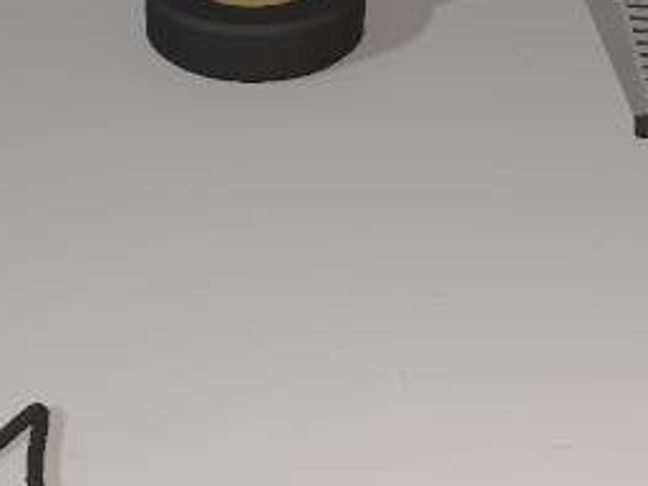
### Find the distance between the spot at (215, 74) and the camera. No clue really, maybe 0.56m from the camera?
Approx. 0.883m.

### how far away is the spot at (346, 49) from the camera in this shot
Approx. 0.902m.

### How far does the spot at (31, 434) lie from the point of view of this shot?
Approx. 0.646m.

